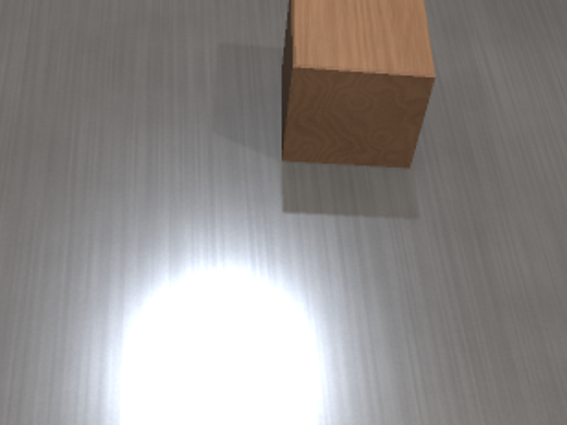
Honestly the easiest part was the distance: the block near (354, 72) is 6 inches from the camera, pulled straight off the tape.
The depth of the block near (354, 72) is 6 inches.
